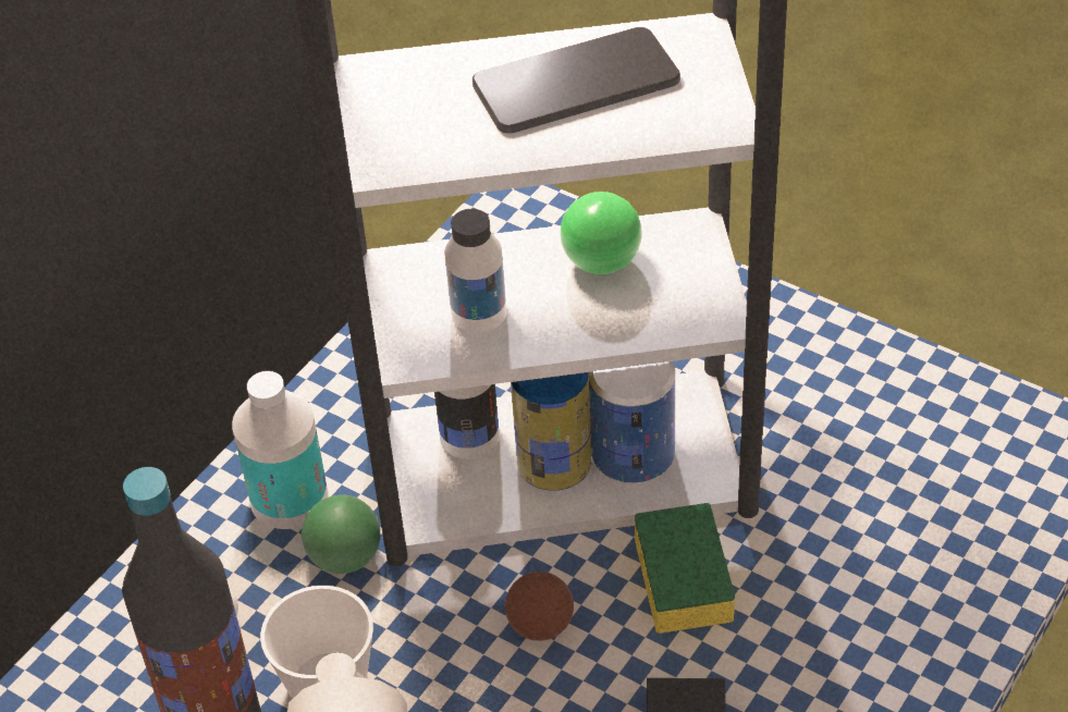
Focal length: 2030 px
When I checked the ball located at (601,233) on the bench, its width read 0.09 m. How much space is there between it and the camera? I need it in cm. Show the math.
True span ≈ 9.0 cm, as given
Opposite edges: (564, 214), (637, 251)
Apparent span = √((637 - 564)² + (251 - 214)²) = 82 px
Depth = focal length × true span / apparent span = 2030 × 9.0 / 82 = 222.8 cm
